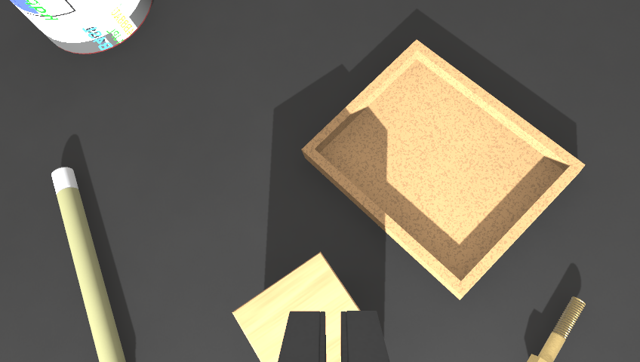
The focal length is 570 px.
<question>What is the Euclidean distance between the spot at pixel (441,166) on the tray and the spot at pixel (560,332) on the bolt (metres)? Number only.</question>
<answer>0.086</answer>
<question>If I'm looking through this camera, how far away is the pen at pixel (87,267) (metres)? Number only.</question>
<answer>0.266</answer>
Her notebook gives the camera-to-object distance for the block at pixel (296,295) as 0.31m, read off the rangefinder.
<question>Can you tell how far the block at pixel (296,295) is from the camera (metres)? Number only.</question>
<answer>0.31</answer>
